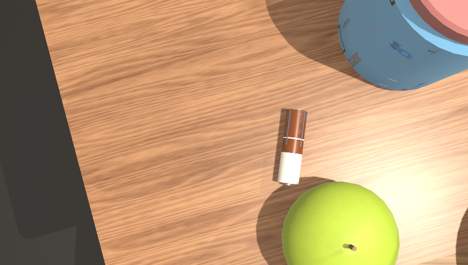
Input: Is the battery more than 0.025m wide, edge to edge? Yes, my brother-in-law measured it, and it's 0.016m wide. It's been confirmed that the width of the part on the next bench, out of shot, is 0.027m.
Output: No.
